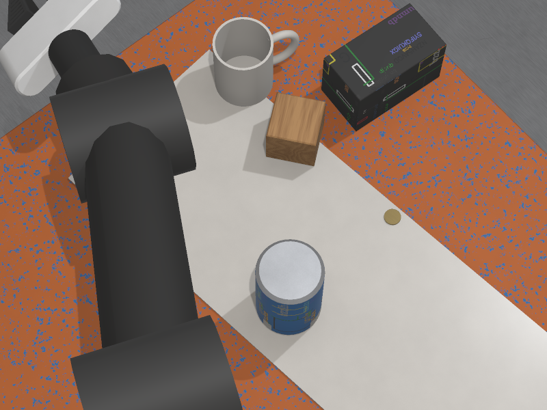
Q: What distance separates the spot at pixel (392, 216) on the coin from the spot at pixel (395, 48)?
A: 0.196 m
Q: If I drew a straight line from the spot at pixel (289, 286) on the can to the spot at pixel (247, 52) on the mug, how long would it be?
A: 0.354 m
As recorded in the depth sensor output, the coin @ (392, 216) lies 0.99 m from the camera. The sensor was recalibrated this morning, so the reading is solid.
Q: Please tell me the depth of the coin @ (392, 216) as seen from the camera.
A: 0.99 m
